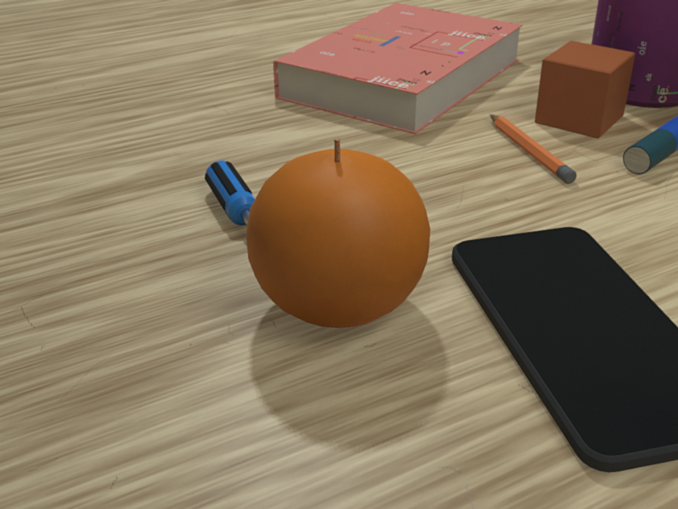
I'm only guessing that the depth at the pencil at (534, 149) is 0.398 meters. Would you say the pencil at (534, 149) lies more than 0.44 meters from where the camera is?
Yes

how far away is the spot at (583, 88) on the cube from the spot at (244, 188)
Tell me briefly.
They're about 0.237 meters apart.

